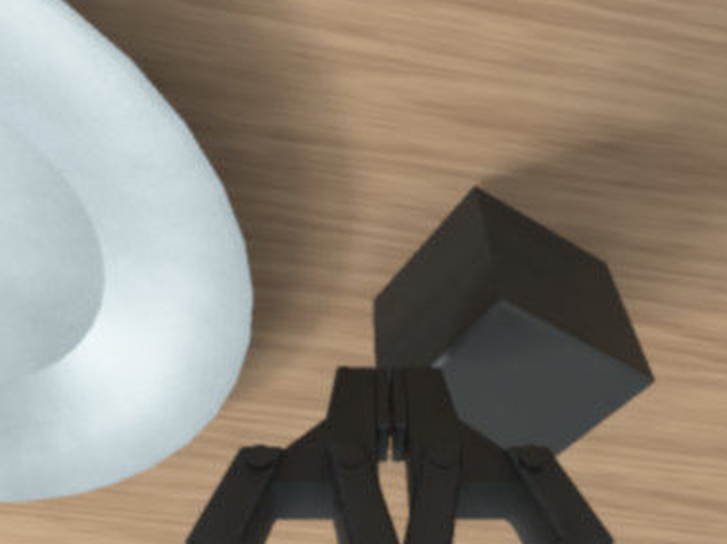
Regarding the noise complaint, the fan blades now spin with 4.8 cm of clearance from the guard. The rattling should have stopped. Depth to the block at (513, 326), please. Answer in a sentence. The block at (513, 326) sits about 15.1 cm away.
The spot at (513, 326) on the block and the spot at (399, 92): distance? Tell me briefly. Roughly 5.6 cm in a straight line.
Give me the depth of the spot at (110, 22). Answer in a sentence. It's roughly 15.5 cm from the lens.
